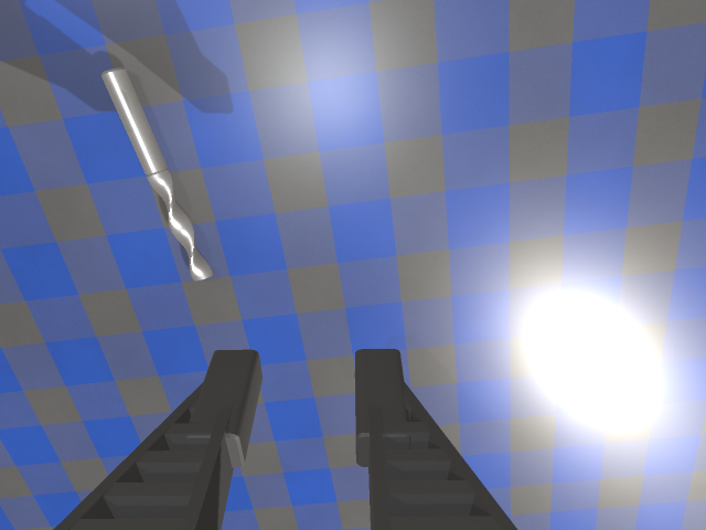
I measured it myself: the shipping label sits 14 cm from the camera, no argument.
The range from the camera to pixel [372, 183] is 16.2 cm.
